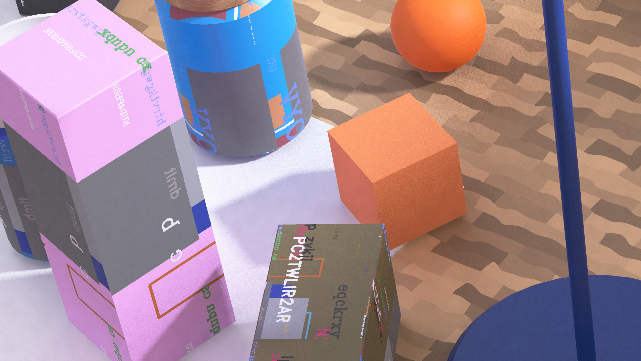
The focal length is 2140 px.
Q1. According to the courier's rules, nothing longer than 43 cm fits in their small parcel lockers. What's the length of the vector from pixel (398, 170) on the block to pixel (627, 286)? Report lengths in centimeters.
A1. 14 cm

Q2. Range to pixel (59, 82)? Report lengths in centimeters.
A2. 108 cm

